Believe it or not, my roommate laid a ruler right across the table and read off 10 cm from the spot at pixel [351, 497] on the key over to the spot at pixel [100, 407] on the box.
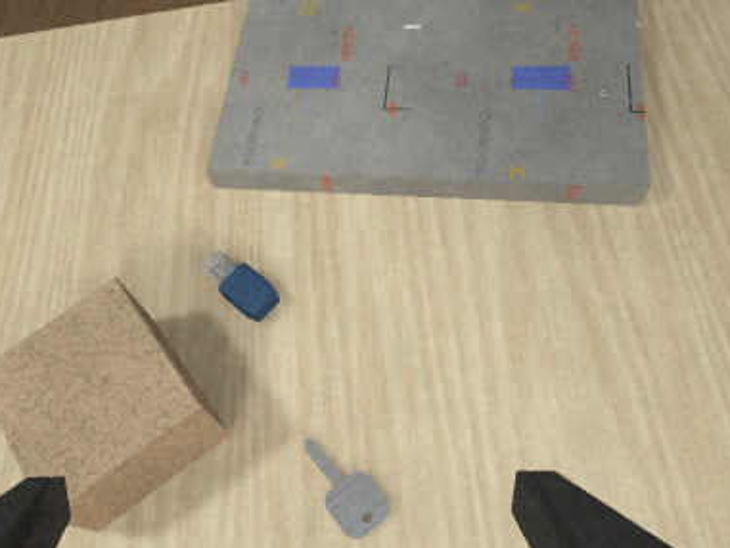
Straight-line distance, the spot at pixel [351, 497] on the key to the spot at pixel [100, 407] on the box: 10 cm.
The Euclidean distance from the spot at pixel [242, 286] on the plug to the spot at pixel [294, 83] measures 11 cm.
